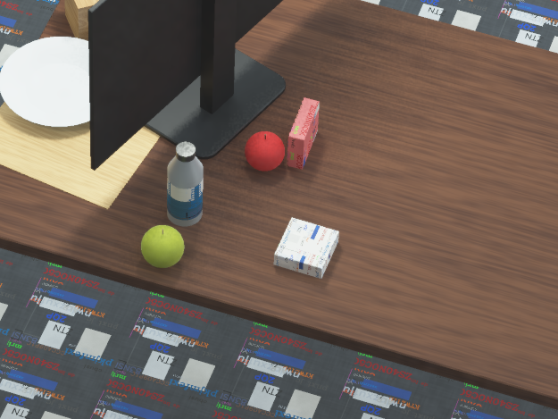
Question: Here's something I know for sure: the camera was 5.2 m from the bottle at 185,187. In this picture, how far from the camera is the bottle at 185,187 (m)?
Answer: 5.2 m.

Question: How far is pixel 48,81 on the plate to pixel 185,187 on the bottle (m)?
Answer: 0.39 m.

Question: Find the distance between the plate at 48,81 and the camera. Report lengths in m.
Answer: 5.46 m.

